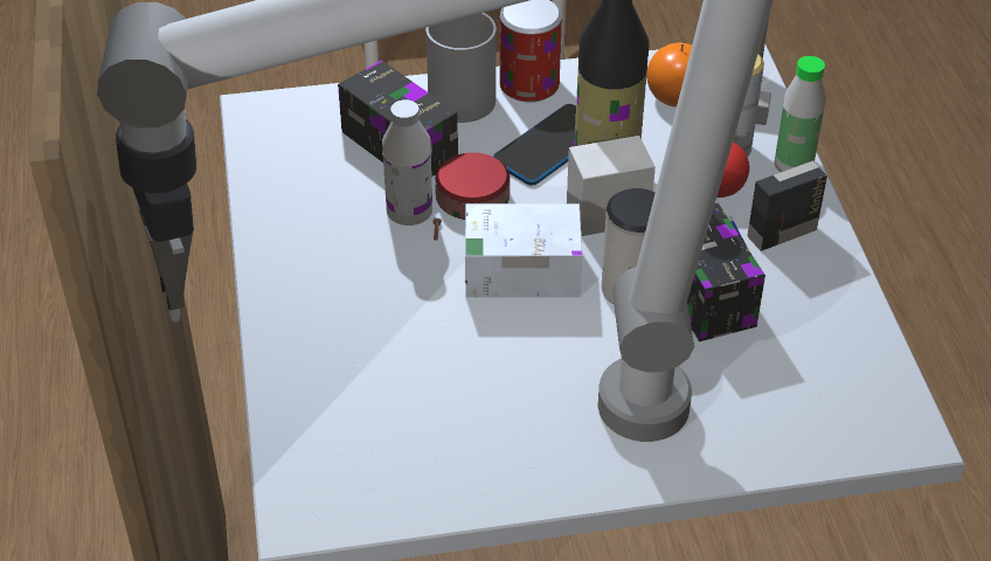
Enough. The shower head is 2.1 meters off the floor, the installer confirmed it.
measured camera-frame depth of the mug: 1.9 meters
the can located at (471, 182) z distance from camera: 1.8 meters
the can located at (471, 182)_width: 0.1 meters
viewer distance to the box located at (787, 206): 1.8 meters
